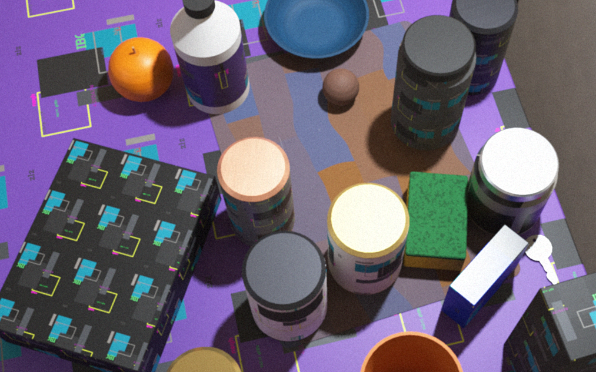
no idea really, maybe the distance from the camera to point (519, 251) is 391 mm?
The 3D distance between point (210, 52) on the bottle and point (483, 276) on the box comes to 339 mm.
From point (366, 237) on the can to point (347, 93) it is 213 mm.
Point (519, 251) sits 808 mm from the camera.
